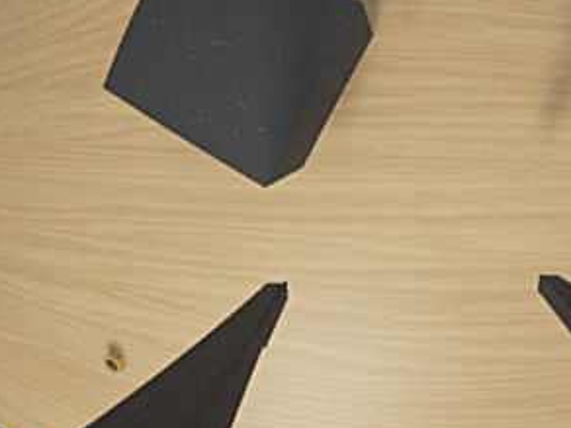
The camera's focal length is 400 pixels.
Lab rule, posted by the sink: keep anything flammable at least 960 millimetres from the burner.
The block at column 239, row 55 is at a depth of 110 millimetres.
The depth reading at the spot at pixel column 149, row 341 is 211 millimetres.
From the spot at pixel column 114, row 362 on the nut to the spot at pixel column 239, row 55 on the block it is 195 millimetres.
